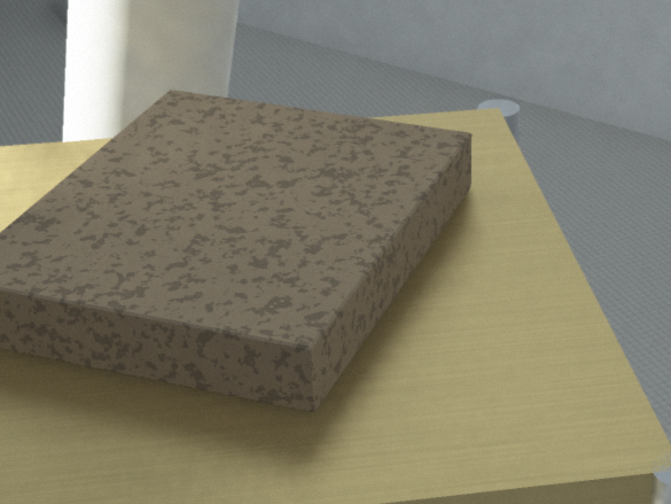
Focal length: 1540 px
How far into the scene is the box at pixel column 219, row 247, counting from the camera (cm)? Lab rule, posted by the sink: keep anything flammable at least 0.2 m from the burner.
51.8 cm
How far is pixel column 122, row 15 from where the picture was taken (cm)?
70.2 cm
